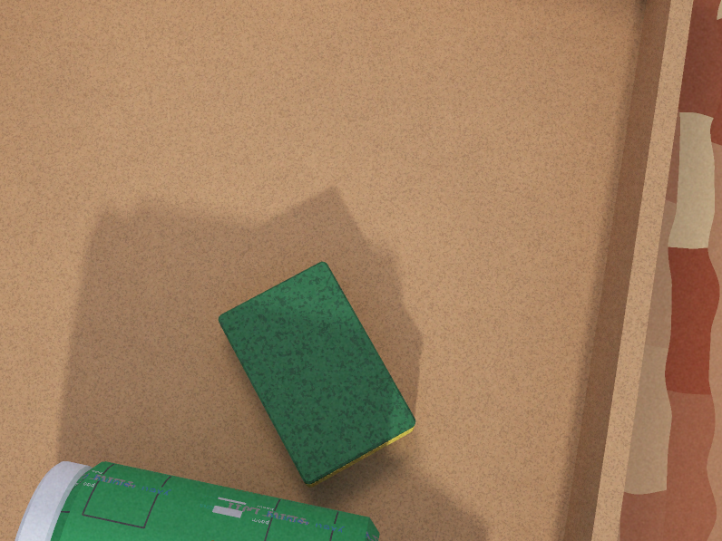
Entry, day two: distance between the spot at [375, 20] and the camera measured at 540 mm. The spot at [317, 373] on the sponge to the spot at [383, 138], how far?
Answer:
122 mm.
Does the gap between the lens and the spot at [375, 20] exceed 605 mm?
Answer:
Nope.
